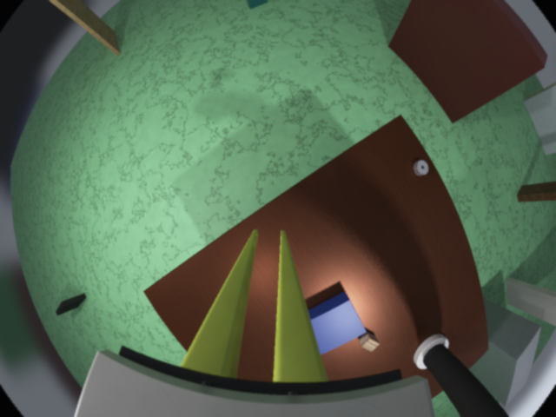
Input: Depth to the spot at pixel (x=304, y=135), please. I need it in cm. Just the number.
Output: 100.3
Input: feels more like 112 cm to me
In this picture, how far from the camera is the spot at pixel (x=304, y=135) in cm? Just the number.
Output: 100.3
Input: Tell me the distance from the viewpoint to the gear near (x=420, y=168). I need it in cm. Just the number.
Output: 29.5
